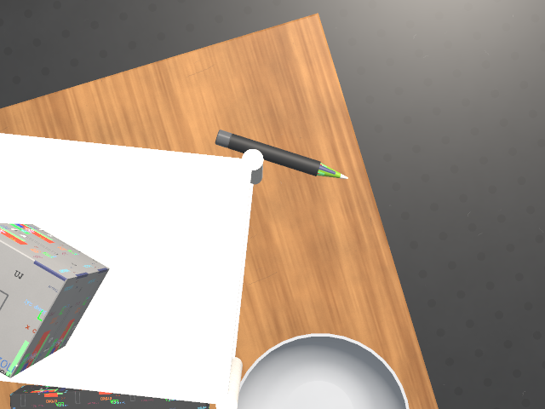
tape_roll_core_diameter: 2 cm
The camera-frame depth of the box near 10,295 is 72.1 cm.
